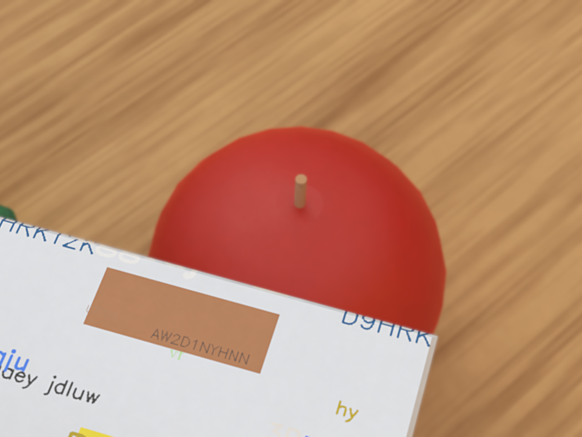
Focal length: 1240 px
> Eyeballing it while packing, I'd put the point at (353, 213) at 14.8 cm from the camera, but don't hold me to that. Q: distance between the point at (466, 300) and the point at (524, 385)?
2.9 cm
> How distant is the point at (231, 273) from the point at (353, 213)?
3.1 cm
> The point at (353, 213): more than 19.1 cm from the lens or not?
Yep
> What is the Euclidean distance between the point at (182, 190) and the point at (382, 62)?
11.5 cm
